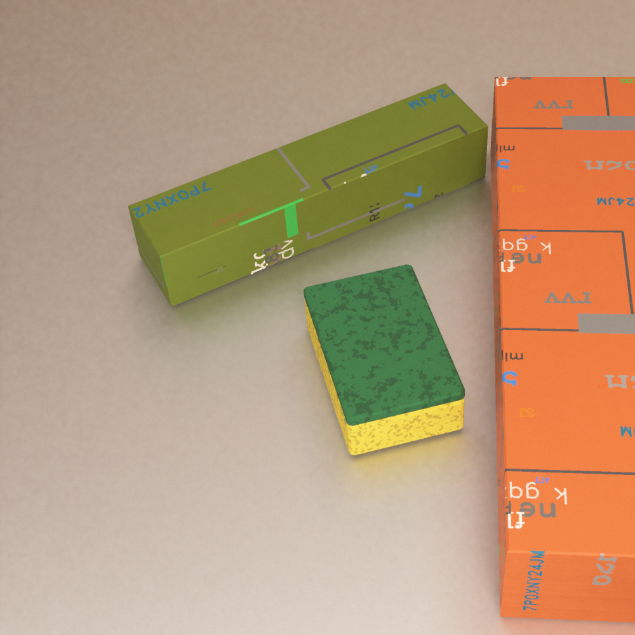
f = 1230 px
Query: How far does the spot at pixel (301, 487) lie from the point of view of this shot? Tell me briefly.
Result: The depth is 57.4 cm.
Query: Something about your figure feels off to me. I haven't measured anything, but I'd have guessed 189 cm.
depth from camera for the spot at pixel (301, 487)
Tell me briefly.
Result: About 57.4 cm.
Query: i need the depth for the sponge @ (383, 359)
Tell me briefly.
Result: The depth is 58.4 cm.
